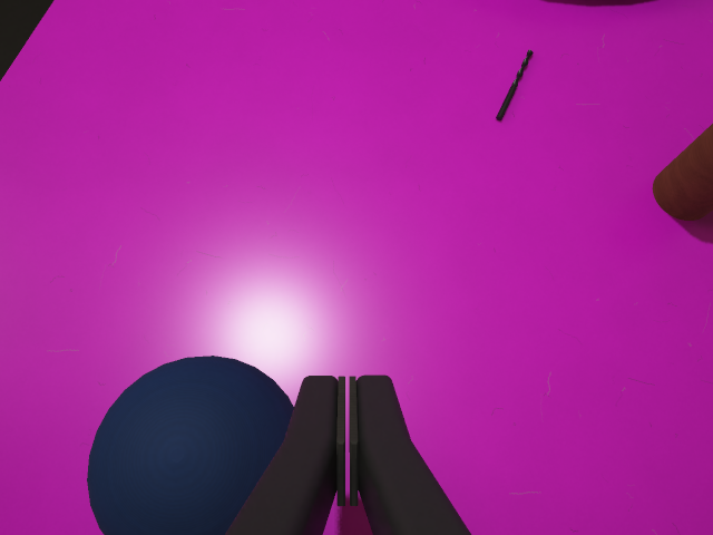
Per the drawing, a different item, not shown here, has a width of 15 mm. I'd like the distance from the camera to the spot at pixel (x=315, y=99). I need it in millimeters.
273 mm.
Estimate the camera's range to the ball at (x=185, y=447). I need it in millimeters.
149 mm.
